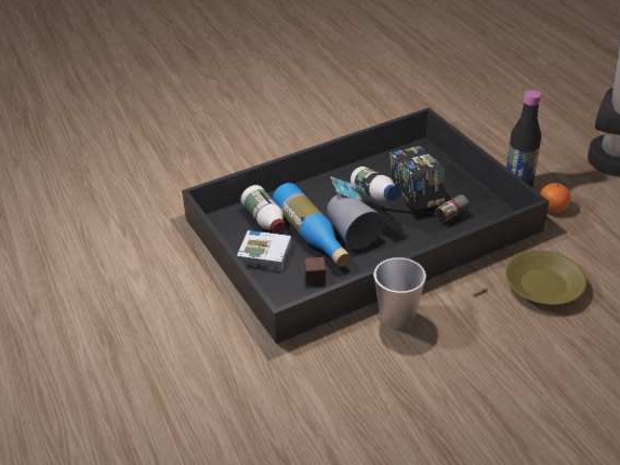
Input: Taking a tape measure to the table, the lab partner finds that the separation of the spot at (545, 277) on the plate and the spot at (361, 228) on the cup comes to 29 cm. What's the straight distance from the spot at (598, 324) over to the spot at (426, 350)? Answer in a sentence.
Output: It comes to 25 cm.
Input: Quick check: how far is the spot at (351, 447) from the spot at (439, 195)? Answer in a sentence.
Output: It comes to 48 cm.
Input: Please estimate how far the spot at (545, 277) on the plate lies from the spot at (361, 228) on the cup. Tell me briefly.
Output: 29 cm
